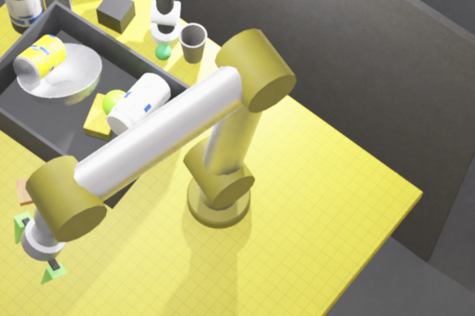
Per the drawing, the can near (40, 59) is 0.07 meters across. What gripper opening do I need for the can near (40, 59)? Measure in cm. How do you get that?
True span = 7.0 cm (from the question)
Answer: 7.0 cm
